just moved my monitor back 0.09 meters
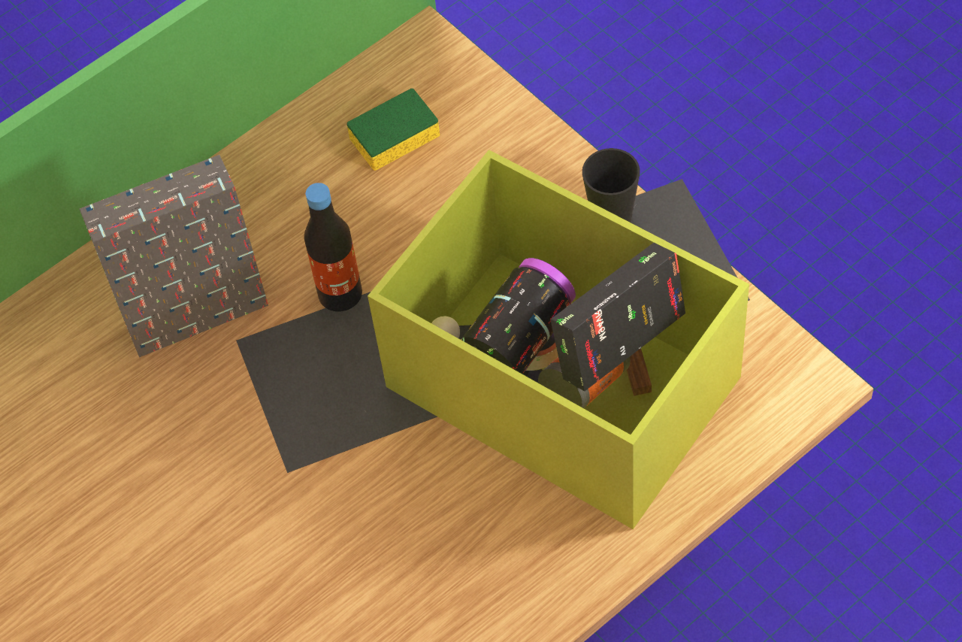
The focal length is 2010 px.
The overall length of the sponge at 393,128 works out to 0.12 meters.
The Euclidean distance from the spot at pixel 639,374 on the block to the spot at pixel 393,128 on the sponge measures 0.52 meters.
